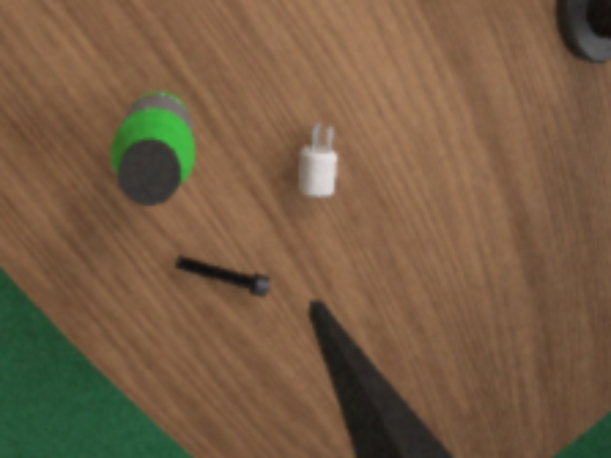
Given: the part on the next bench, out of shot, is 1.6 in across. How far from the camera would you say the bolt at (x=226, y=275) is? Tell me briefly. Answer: The camera is 14.7 in from the bolt at (x=226, y=275).
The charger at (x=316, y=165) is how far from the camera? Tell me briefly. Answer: 13.4 in from the camera.
